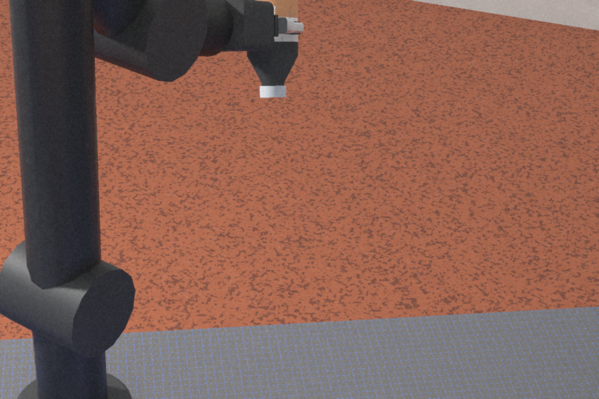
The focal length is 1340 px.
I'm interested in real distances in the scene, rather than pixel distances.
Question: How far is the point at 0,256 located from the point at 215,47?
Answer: About 1.57 m apart.

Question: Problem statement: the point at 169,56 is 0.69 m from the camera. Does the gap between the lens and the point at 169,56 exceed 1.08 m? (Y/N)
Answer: N

